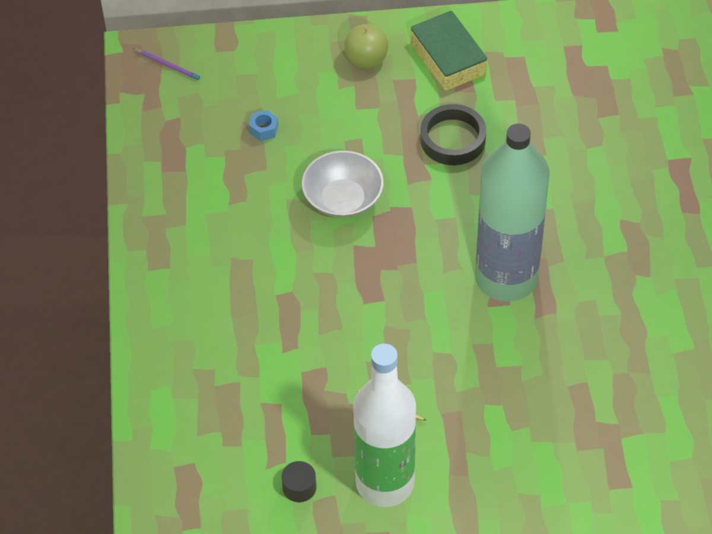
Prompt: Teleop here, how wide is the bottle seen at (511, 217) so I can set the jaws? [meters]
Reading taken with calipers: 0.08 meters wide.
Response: 0.08 meters

